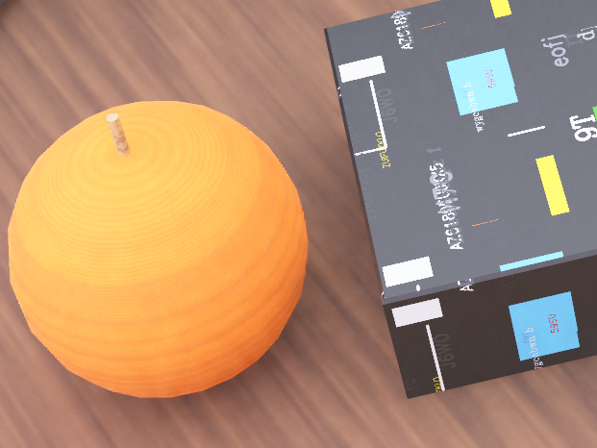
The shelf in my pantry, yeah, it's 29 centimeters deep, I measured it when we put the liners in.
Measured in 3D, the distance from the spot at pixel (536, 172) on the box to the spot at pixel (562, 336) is 3 centimeters.
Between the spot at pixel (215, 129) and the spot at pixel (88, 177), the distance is 3 centimeters.
